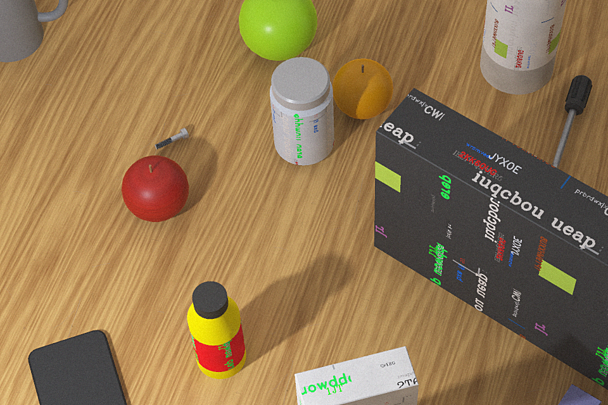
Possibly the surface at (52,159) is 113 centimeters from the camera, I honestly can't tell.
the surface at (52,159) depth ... 140 centimeters
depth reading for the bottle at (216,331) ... 119 centimeters
